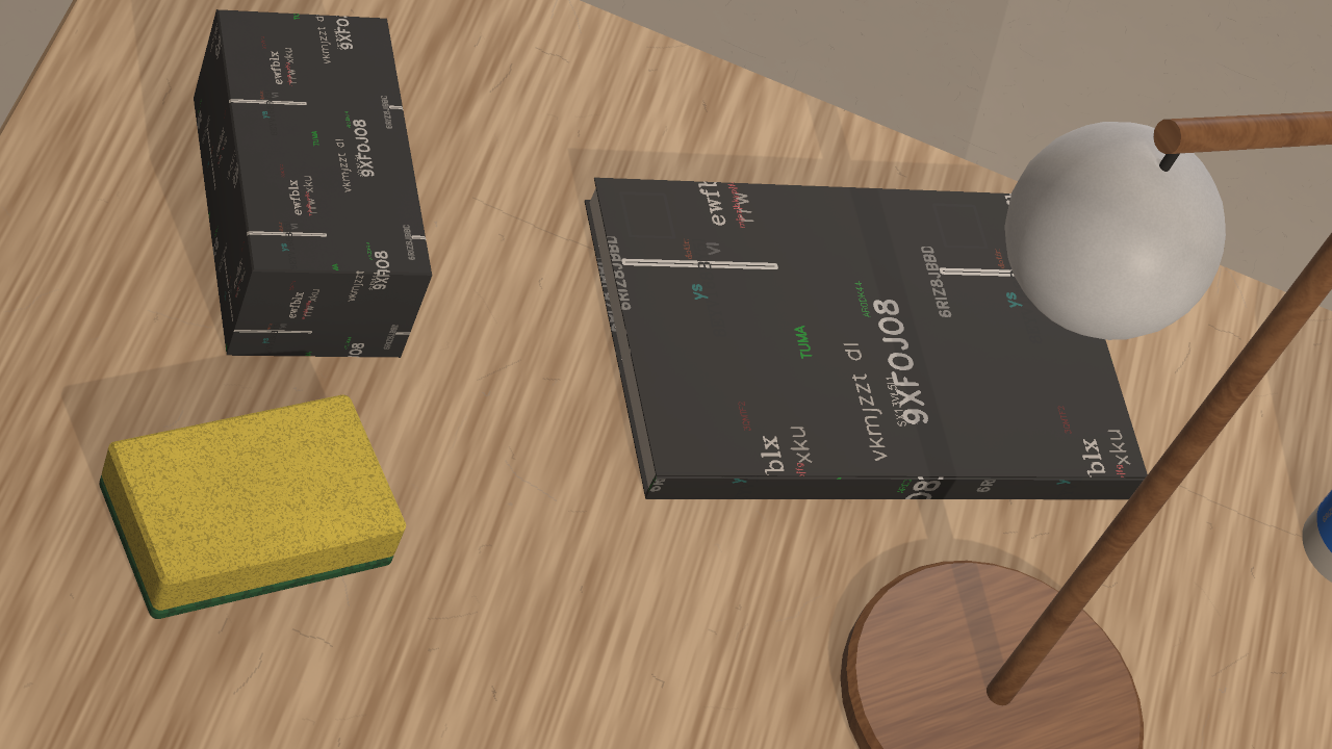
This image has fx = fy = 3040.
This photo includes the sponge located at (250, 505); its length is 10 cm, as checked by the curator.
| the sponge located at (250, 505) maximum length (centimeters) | 10 |
